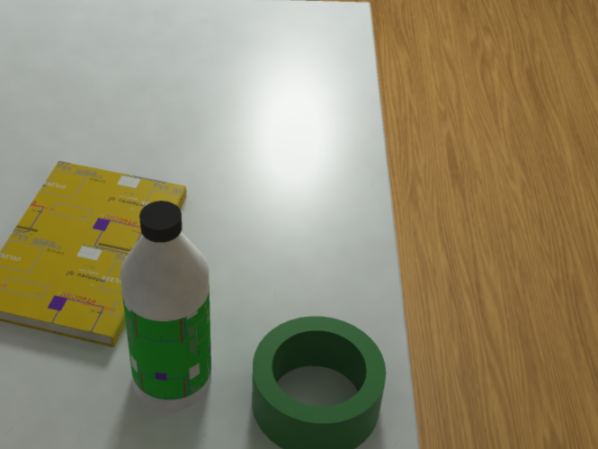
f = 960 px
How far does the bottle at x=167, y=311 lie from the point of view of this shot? About 27.8 inches.
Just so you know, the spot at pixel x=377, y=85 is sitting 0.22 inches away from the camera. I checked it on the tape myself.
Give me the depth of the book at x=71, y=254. About 35.3 inches.
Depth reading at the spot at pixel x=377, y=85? 0.22 inches can't be right. It looks like about 44.7 inches.
